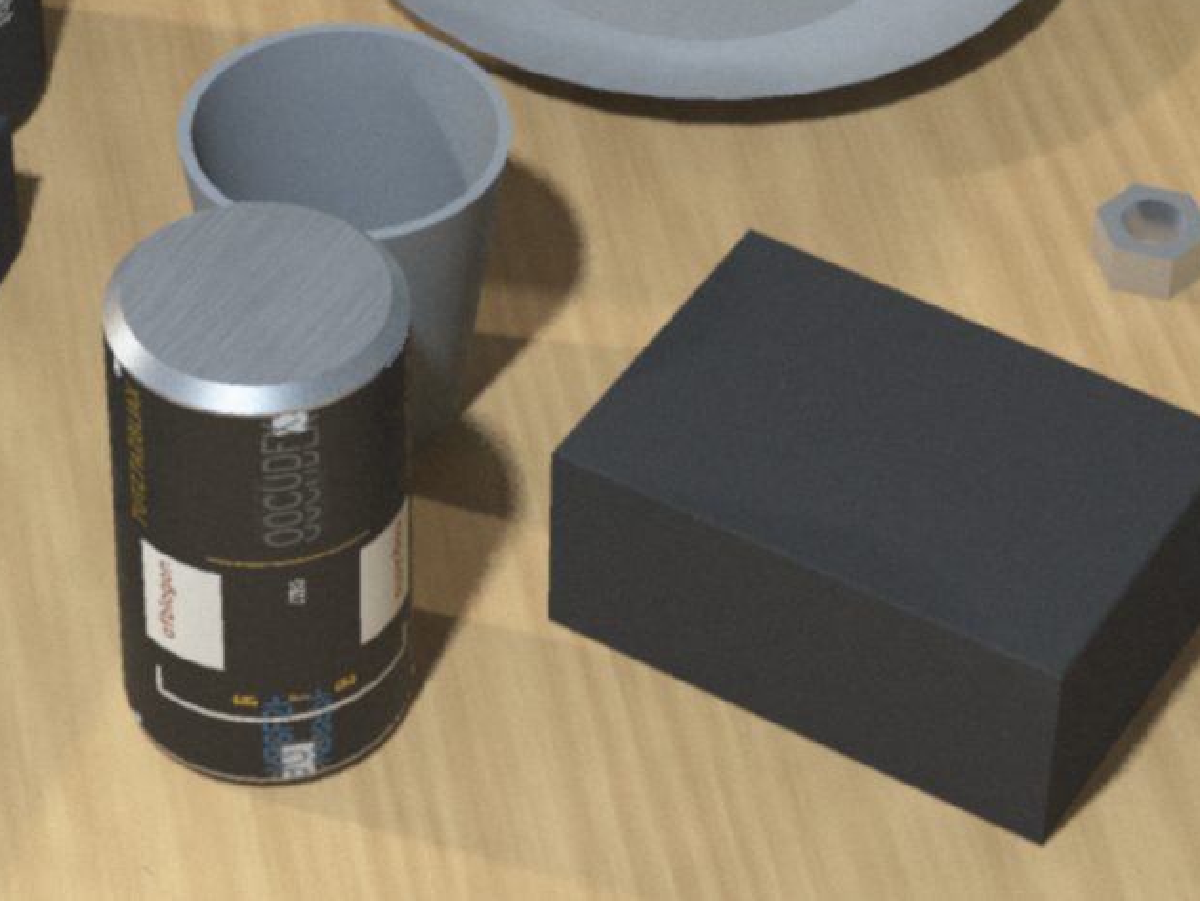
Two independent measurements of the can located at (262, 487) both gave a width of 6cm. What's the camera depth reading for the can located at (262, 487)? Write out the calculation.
Real span = 6.0 cm (from the question)
Opposite edges: (113, 491), (411, 491)
Apparent span = 411 − 113 = 298 px
Focal length ≈ 5010 px
Distance = focal length × real span ÷ apparent span = 5010 × 6.0 ÷ 298 = 100.9 cm
